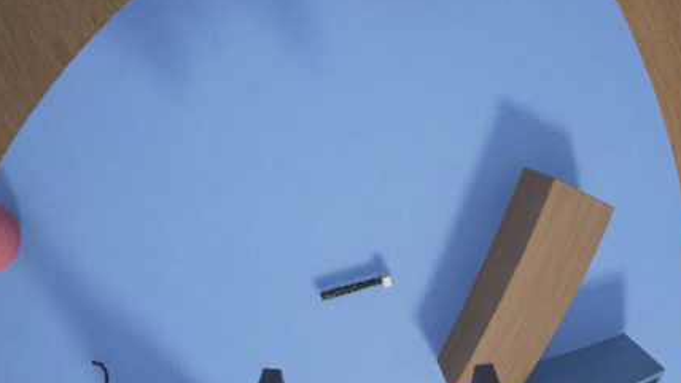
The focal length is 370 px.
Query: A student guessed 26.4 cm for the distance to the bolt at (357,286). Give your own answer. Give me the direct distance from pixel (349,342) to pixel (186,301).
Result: Roughly 10 cm
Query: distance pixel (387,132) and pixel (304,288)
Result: Roughly 9.5 cm
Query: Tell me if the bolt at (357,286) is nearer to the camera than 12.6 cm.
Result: No
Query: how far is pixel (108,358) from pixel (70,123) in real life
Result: Roughly 15.7 cm
